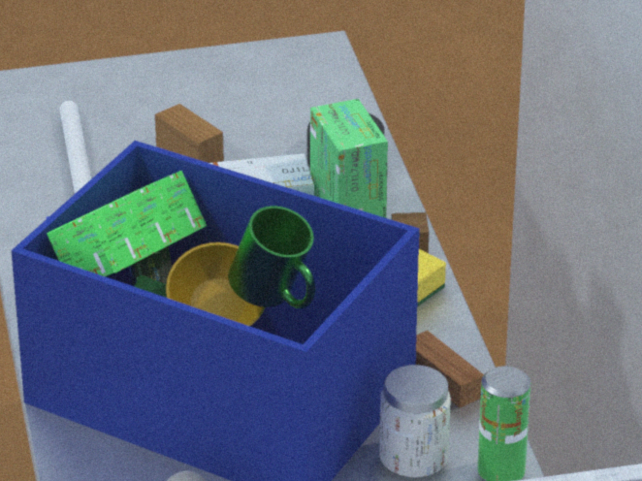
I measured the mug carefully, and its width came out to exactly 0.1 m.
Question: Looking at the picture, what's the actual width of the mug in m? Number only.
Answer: 0.1

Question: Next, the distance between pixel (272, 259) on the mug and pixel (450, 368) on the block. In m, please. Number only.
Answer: 0.35

